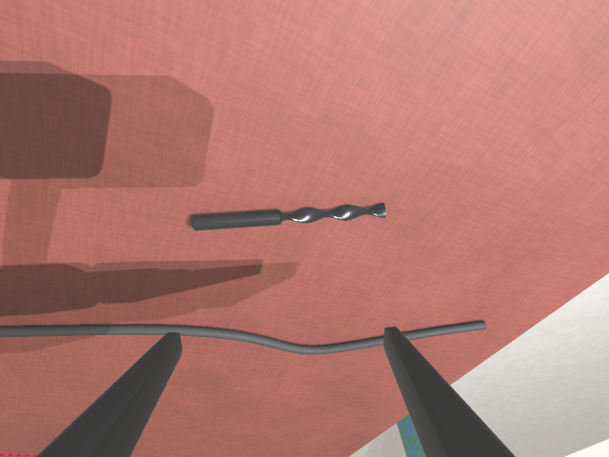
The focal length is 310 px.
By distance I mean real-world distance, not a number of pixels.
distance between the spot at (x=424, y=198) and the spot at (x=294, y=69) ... 0.087 meters
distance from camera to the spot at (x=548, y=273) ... 0.199 meters
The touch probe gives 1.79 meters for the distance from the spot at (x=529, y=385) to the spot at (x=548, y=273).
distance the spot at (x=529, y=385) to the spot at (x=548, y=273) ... 1.79 meters
